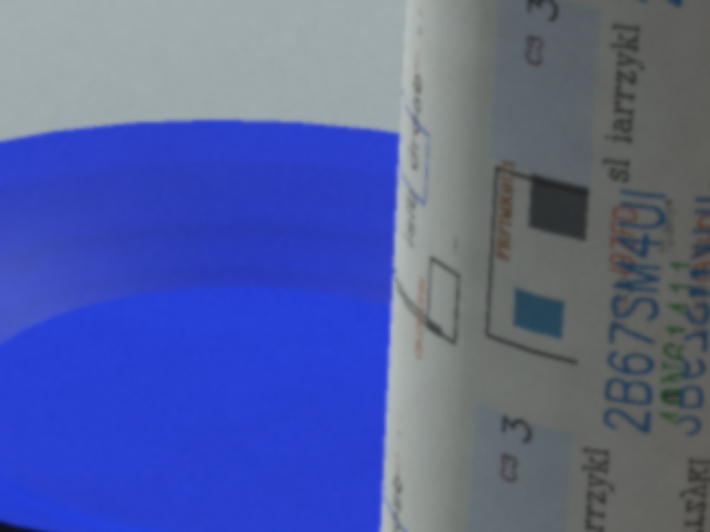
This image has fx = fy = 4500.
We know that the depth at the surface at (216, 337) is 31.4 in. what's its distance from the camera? The surface at (216, 337) has a depth from the camera of 31.4 in.
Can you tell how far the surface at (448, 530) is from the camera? The range from the camera to the surface at (448, 530) is 23.7 in.
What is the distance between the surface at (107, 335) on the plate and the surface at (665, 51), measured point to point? The segment joining the surface at (107, 335) on the plate and the surface at (665, 51) has a length of 10 in.
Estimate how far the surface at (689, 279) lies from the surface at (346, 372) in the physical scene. The vector from the surface at (346, 372) to the surface at (689, 279) has a length of 8.7 in.
